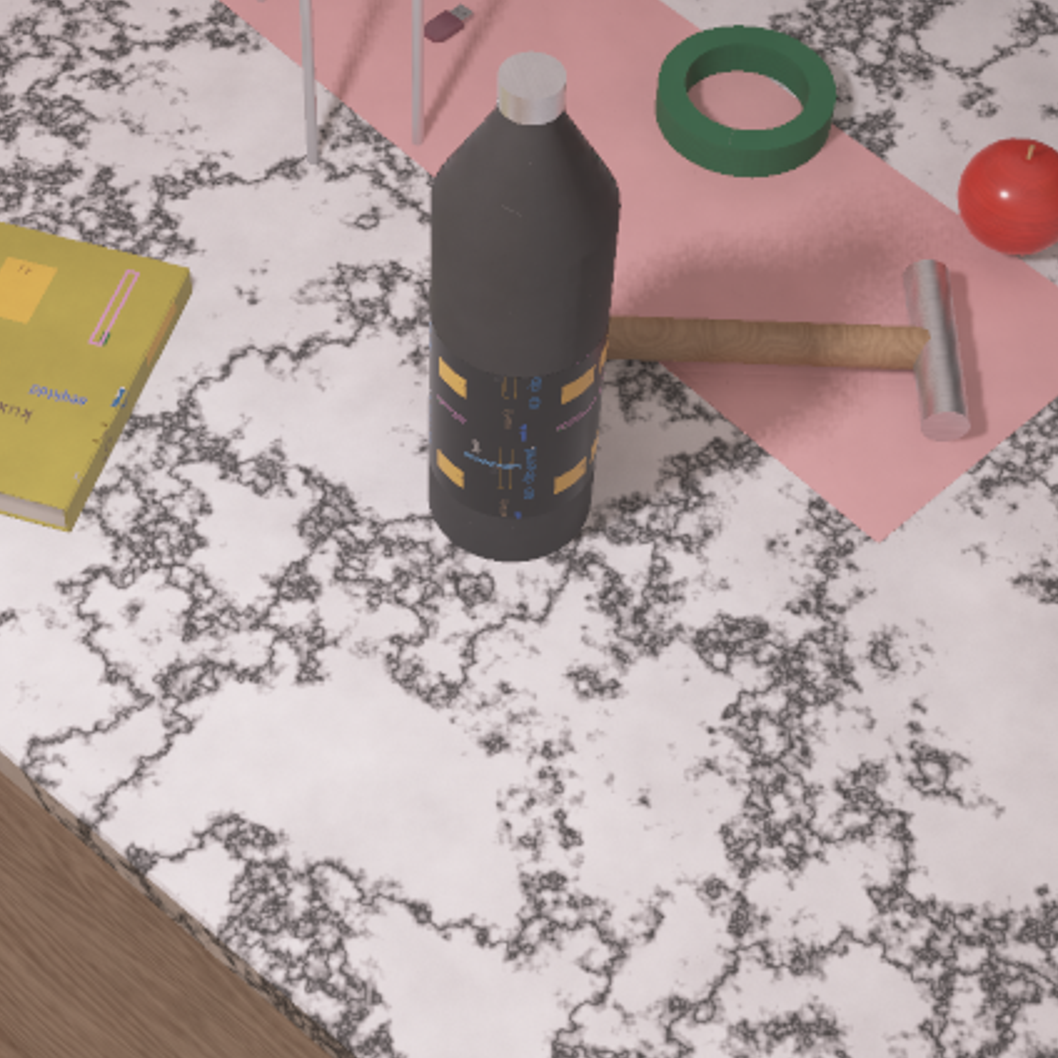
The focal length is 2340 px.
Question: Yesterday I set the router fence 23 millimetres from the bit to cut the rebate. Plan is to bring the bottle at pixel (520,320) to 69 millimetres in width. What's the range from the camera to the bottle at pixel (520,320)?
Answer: 1077 millimetres

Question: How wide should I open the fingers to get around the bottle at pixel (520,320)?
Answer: 84 millimetres

